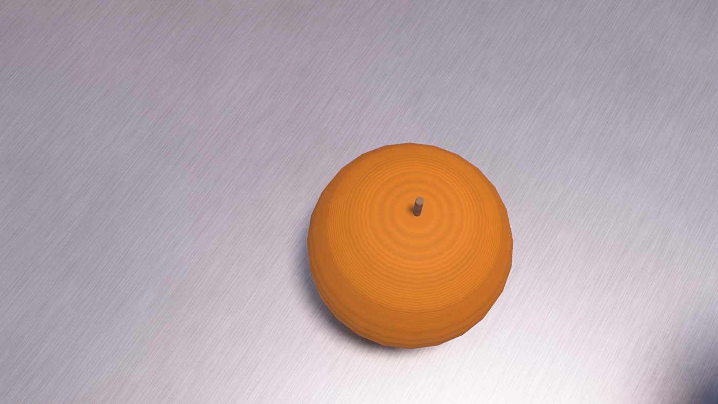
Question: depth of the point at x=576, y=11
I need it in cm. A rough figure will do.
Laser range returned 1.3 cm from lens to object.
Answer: I think there's been a mix-up: it looks like 34 cm, not 1.3 cm.

